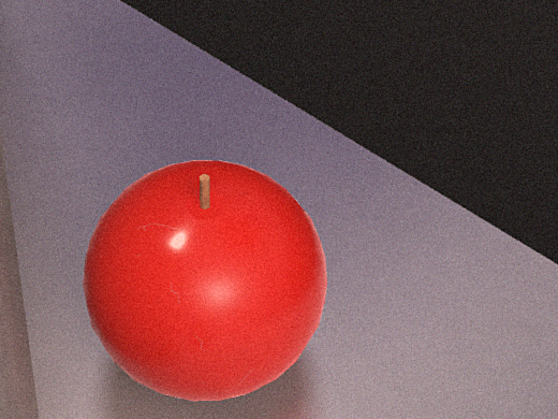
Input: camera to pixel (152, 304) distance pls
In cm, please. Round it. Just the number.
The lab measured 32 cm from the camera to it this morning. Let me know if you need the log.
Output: 32
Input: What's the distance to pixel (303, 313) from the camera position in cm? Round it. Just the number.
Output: 33
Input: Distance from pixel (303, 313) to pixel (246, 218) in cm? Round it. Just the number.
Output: 3
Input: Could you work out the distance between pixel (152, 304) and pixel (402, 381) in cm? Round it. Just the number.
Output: 10
